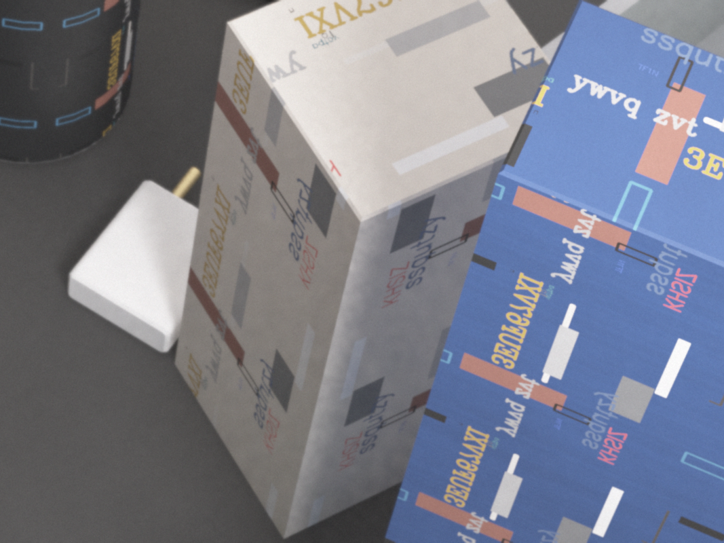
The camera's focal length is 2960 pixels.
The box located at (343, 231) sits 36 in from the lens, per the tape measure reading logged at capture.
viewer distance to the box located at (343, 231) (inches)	36
